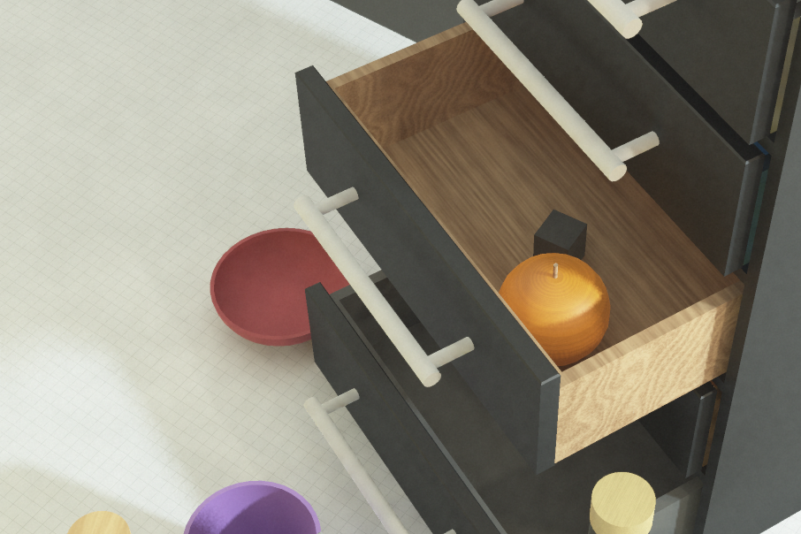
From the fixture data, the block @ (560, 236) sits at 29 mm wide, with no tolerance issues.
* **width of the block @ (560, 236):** 29 mm
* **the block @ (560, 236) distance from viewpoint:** 957 mm
